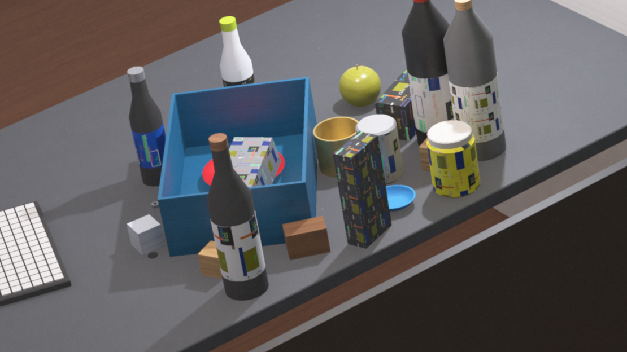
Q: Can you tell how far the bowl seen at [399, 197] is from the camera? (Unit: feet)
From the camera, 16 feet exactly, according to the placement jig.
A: 16
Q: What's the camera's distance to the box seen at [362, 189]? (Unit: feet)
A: 15
